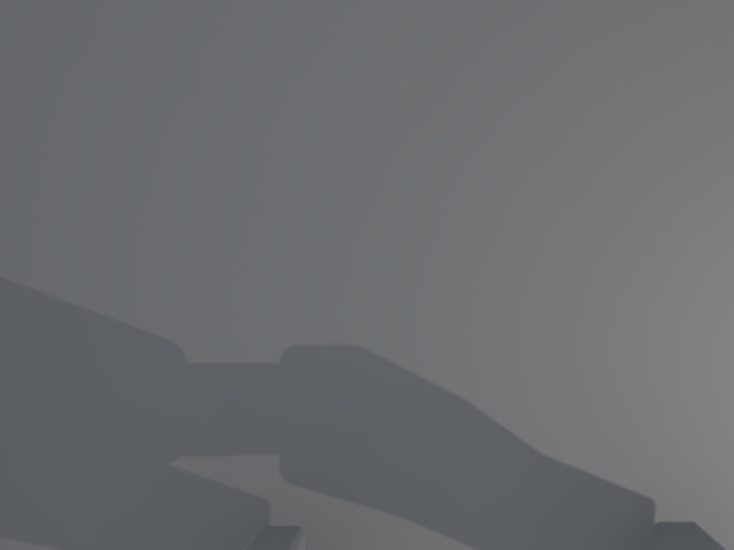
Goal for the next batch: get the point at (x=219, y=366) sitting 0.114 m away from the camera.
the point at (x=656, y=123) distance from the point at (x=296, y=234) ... 0.076 m
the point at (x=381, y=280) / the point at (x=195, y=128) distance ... 0.048 m
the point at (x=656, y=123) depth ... 0.137 m
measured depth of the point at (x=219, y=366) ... 0.149 m
